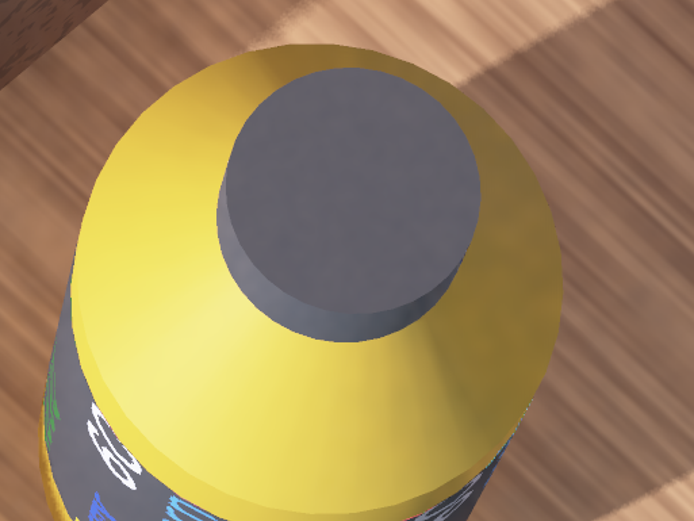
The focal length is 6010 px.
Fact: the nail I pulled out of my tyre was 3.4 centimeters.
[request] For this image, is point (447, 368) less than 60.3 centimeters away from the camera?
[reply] nope
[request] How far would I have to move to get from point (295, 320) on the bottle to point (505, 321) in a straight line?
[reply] 3.4 centimeters
